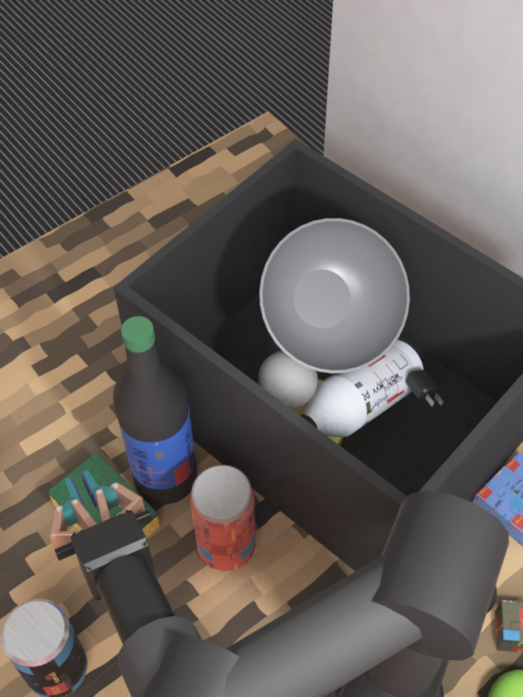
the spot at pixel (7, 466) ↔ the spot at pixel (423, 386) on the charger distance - 50.3 cm
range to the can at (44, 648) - 93 cm
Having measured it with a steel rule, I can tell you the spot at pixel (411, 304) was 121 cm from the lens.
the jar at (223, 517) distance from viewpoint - 98.5 cm
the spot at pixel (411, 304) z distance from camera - 121 cm
